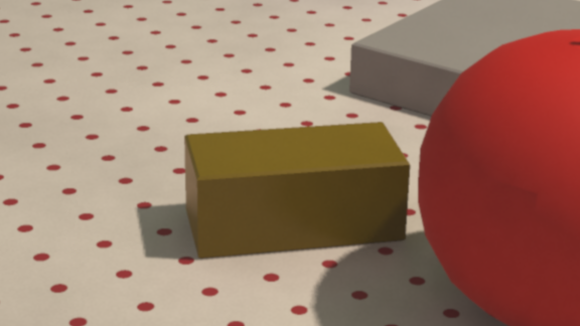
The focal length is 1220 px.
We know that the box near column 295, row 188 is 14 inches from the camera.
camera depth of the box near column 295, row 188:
14 inches.
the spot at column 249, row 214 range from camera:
14 inches.
